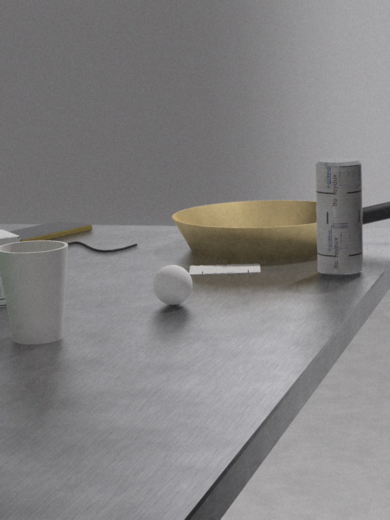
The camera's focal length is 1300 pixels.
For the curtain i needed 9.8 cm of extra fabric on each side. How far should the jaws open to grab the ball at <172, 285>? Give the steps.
Distance from the camera ≈ 138.9 cm
Opposite edges: (153, 284), (192, 284)
Size in the image = 192 − 153 = 39 px
Actual size = distance from the camera × size in the image / focal length = 138.9 × 39 / 1300 = 4.2 cm
